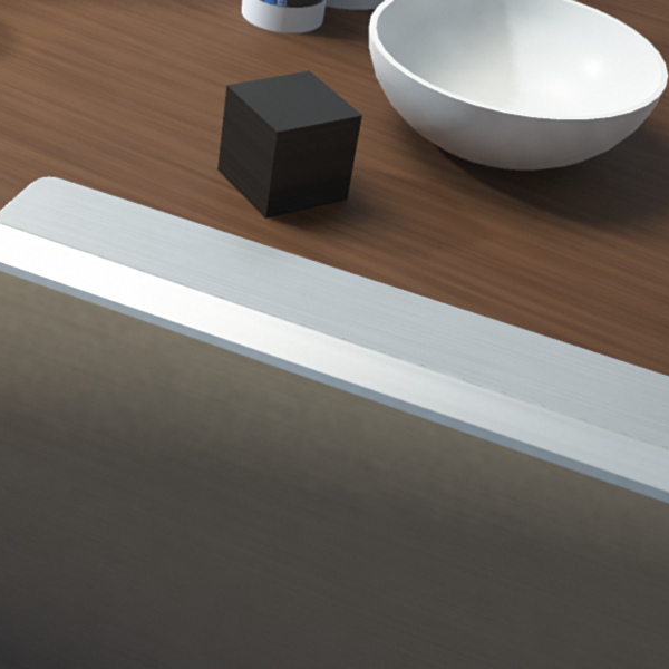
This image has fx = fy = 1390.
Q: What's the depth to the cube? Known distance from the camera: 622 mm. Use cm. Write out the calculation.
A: Depth = 62.2 cm (as stated)
No estimate is needed, so the answer is 62.2 cm.
